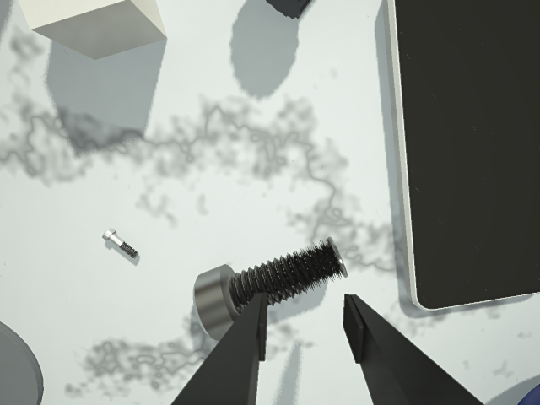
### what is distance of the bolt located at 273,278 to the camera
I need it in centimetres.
11.7 cm

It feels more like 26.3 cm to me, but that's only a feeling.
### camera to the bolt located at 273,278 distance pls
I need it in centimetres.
11.7 cm

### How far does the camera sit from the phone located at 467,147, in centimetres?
12 cm

